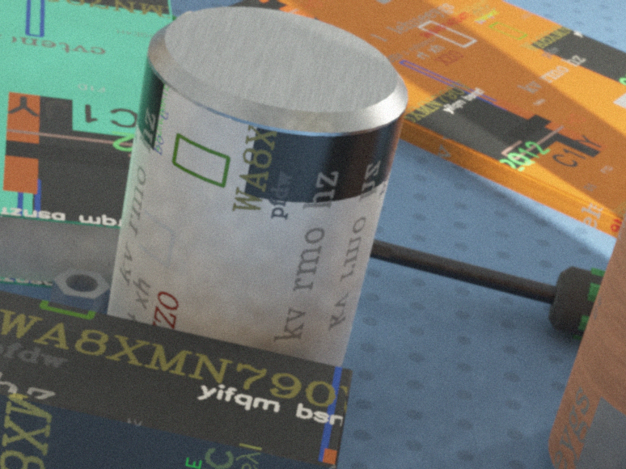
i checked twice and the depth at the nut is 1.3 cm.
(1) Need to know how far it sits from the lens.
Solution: It looks closer to 52.8 cm, so I'd double-check that 1.3 cm.
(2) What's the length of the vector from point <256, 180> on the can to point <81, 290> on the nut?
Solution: 12 cm.
